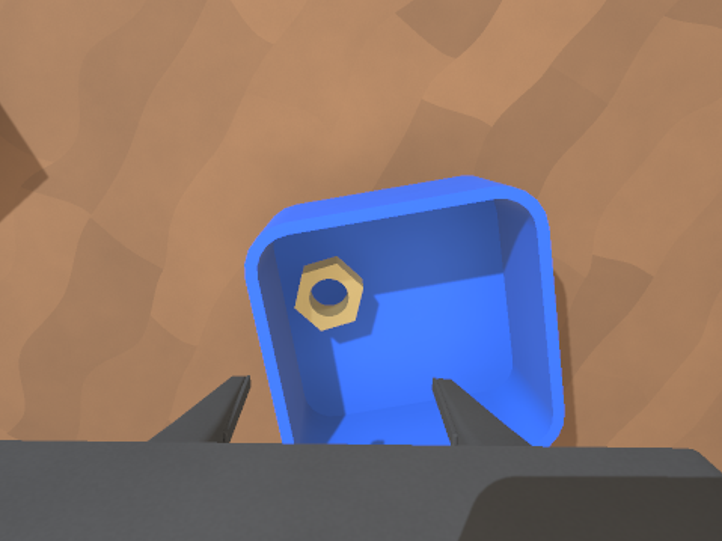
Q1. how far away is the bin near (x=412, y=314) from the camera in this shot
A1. 27.5 cm

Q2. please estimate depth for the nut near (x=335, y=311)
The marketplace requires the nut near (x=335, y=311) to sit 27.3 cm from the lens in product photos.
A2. 26.1 cm

